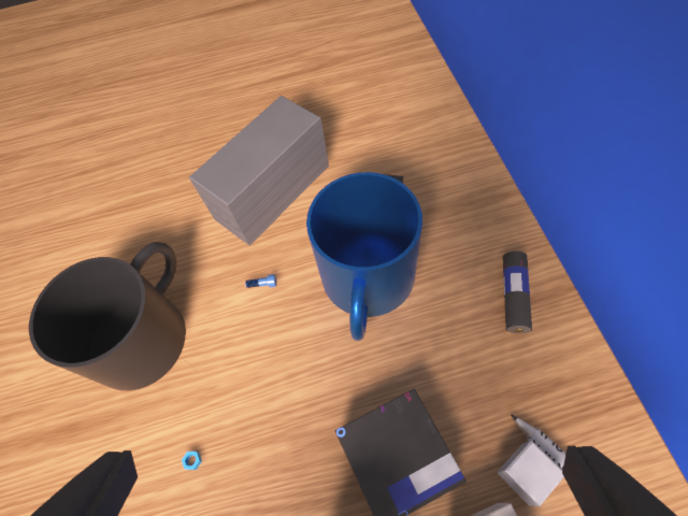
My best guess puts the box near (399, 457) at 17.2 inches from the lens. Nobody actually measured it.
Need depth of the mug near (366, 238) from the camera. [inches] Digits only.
17.6
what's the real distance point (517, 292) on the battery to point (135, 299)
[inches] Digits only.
13.7
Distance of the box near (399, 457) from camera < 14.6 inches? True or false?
true
